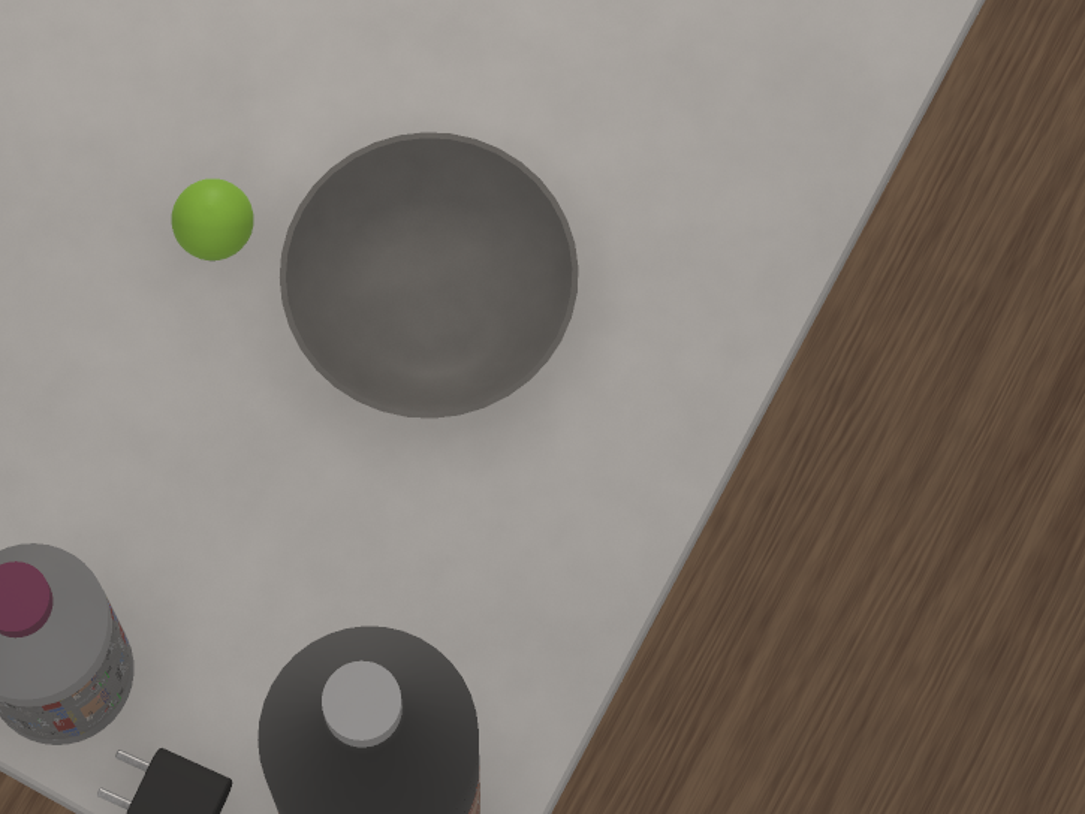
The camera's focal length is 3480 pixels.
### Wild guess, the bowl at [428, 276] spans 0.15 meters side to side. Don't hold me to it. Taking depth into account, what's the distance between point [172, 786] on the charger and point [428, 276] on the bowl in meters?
0.27 meters.

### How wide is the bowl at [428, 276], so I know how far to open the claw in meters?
0.14 meters.

